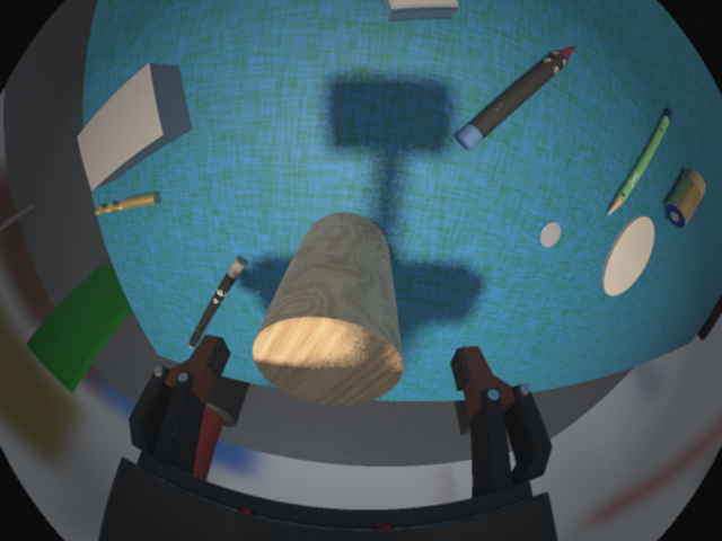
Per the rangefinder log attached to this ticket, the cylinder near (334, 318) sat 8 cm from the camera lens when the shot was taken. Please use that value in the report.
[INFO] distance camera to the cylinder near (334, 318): 8 cm
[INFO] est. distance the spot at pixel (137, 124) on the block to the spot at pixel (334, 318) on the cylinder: 17 cm
